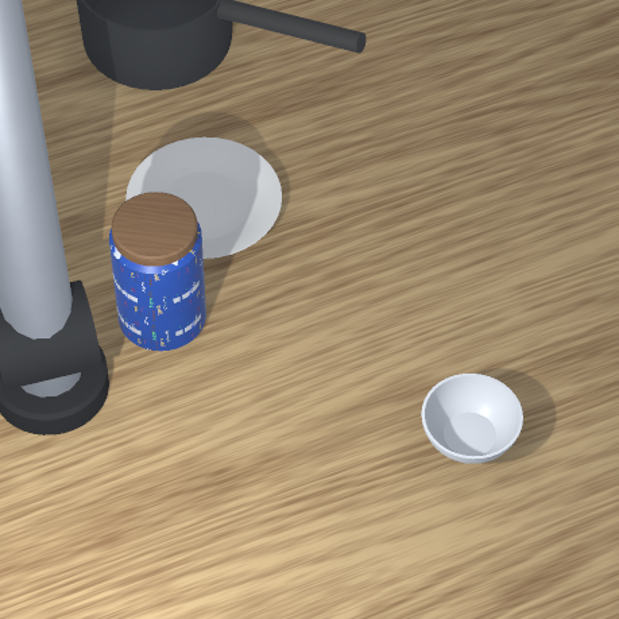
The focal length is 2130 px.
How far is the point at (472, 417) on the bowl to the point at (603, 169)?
35cm
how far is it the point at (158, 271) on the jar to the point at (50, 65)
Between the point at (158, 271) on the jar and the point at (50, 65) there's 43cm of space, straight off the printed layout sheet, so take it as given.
43cm
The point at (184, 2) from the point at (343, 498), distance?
67cm
